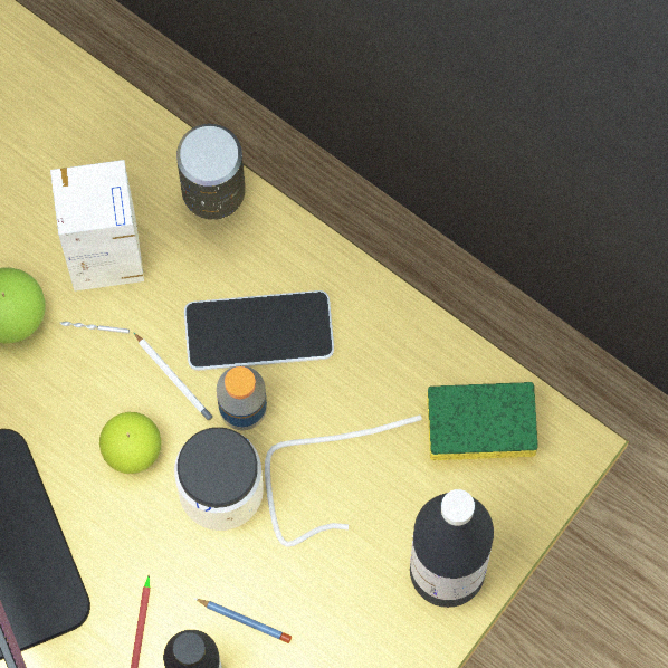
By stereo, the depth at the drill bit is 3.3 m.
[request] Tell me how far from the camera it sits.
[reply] 3.3 m.
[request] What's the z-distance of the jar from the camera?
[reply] 3.15 m.
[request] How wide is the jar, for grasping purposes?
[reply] 0.08 m.
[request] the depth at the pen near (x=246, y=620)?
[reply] 3.21 m.
